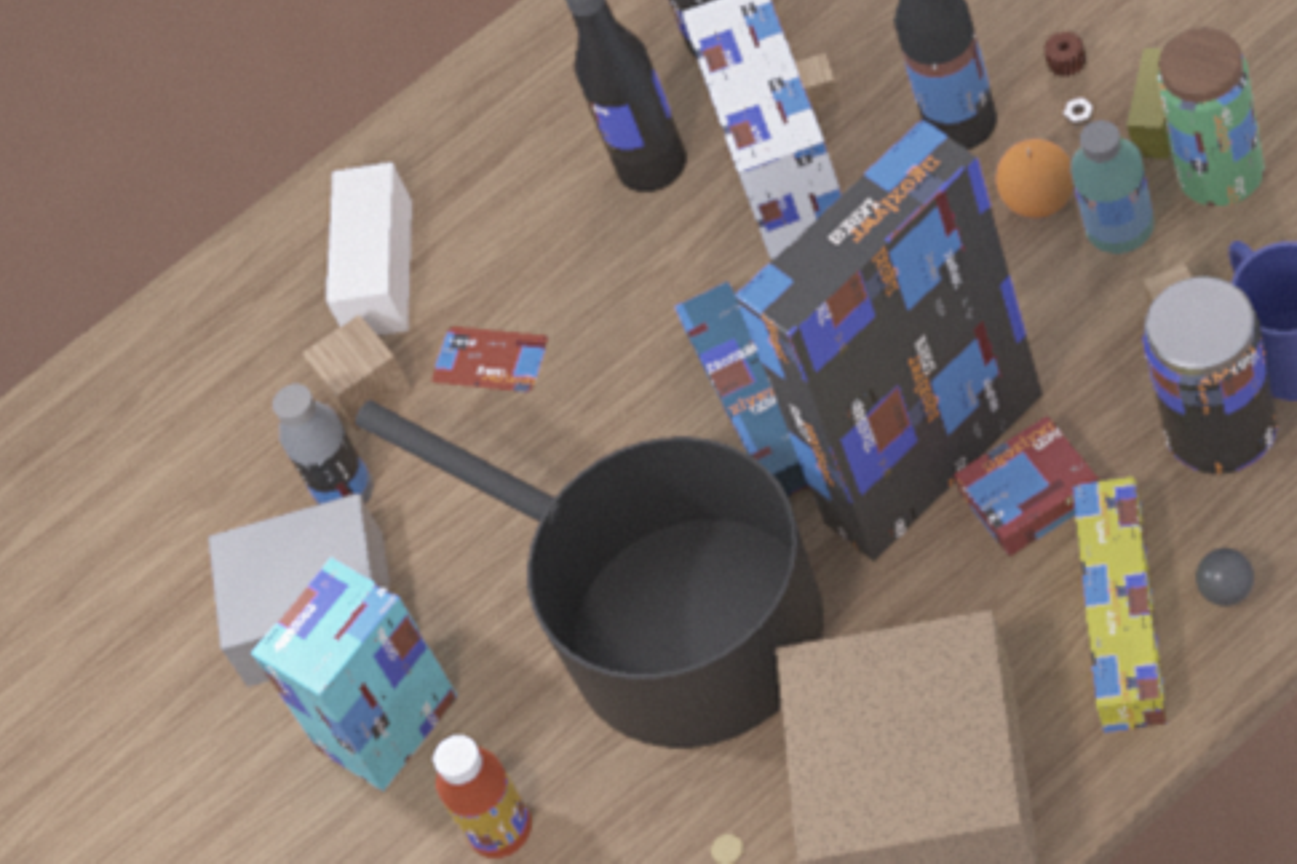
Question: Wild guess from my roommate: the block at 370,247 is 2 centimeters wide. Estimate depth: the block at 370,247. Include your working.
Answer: Actual size ≈ 6.2 cm
Edge pixels: (329, 246), (406, 249)
Apparent size = √((406 - 329)² + (249 - 246)²) = 77 px
Focal length ≈ 3590 px
Distance from the camera = focal length × actual size / apparent size = 3590 × 6.2 / 77 = 289.1 cm
